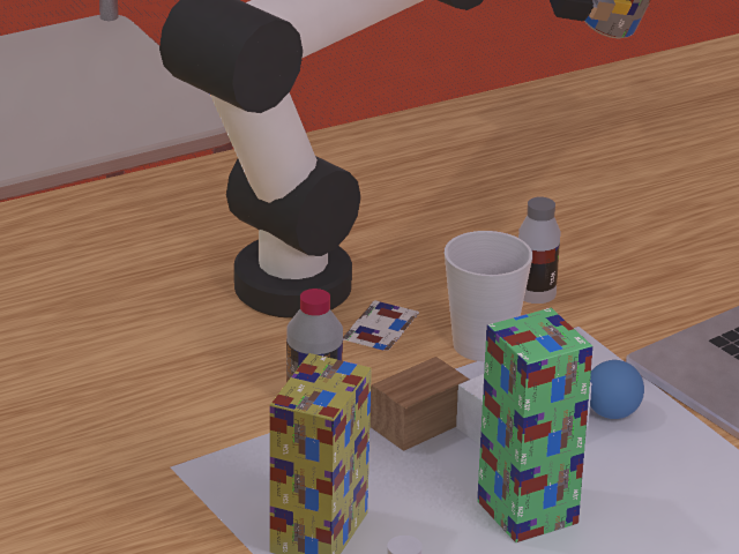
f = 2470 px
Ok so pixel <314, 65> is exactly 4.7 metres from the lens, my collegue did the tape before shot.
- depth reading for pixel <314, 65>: 4.7 metres.
